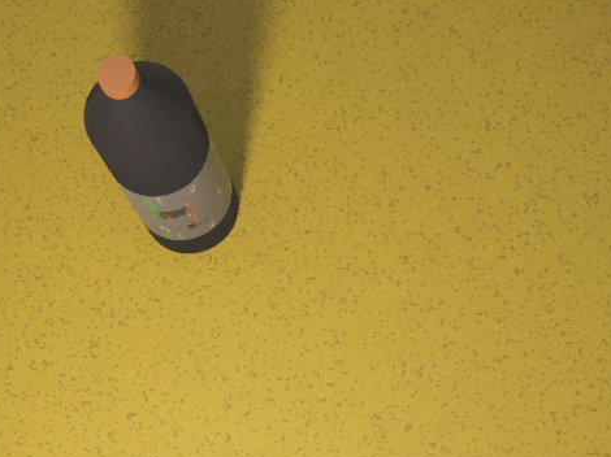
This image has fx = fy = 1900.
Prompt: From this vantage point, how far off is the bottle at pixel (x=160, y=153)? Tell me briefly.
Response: Roughly 1.49 m from the viewpoint.

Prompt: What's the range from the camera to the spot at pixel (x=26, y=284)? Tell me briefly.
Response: 1.73 m, roughly.

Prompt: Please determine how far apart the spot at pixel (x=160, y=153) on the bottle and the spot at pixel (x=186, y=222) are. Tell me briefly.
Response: They're about 0.15 m apart.

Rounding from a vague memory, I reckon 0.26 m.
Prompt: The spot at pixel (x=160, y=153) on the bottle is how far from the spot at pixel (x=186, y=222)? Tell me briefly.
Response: Estimated: 0.15 m.

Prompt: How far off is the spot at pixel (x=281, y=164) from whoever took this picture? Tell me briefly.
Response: 1.73 m.

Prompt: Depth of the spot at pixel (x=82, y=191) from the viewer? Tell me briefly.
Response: 1.75 m, roughly.

